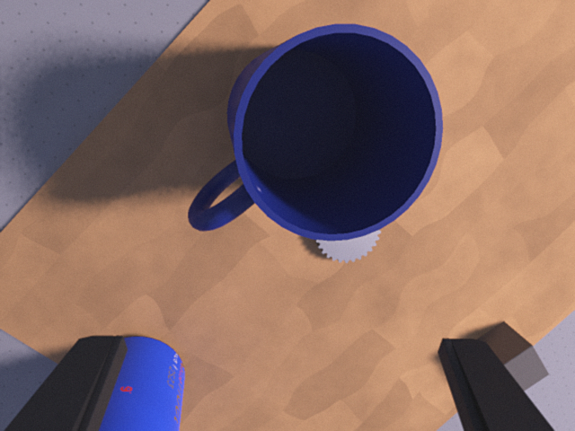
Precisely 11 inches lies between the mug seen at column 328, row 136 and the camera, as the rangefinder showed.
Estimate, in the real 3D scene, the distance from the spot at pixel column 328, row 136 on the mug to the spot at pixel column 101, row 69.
5.6 inches.
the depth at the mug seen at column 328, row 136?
11 inches.
